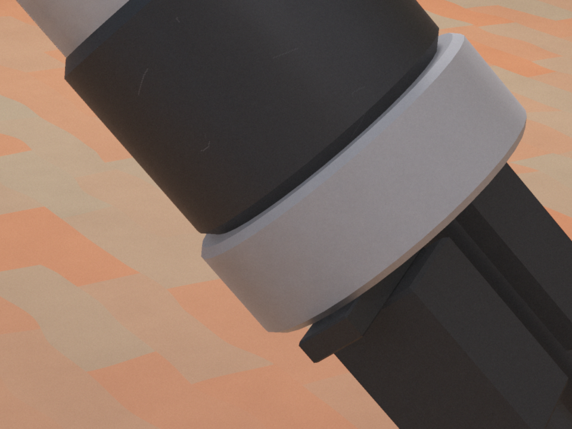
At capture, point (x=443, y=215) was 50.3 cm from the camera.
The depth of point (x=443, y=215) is 50.3 cm.
